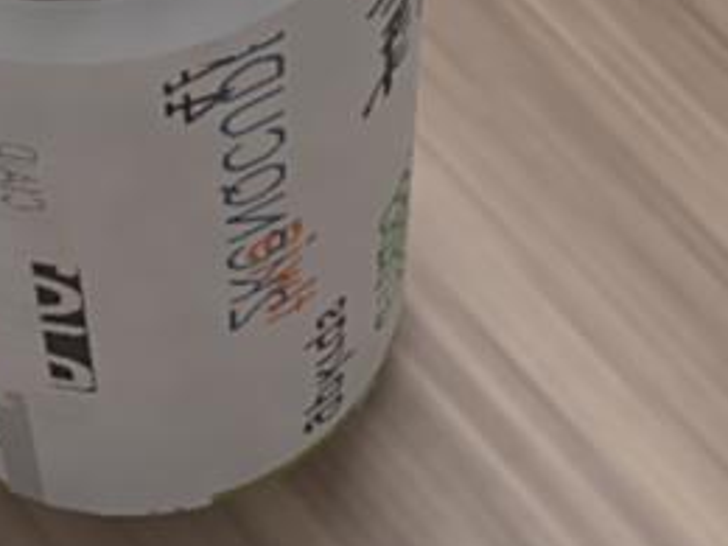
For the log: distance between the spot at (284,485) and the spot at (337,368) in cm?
2.6 cm.
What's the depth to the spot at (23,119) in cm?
27.9 cm.
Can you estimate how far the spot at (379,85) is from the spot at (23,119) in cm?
4.6 cm.
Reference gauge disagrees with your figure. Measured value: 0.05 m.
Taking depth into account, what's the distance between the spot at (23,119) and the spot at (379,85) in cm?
5 cm.
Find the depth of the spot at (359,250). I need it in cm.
36.1 cm.
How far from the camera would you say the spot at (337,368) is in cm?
38.3 cm.
